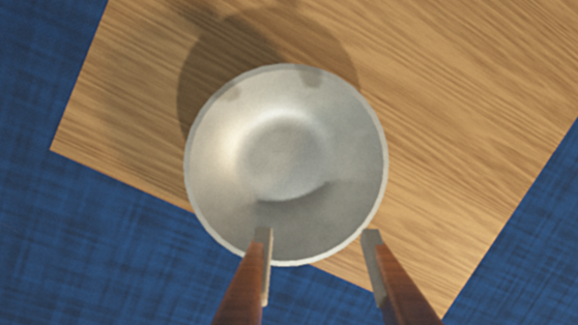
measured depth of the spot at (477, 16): 0.169 meters
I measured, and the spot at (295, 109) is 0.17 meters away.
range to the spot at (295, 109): 0.17 meters
